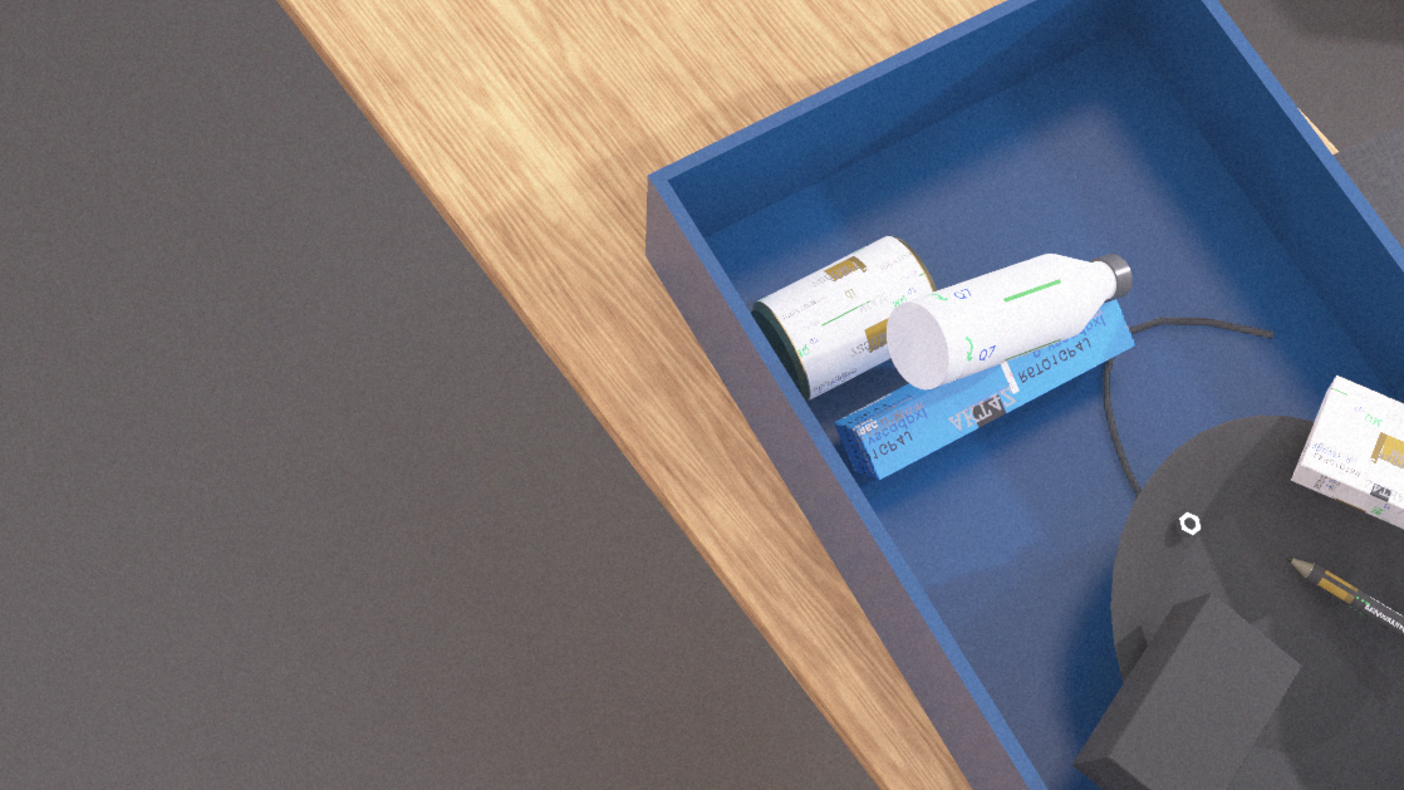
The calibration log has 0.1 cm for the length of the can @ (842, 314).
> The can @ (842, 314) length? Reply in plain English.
0.1 cm can't be right. It looks like about 0.1 m.
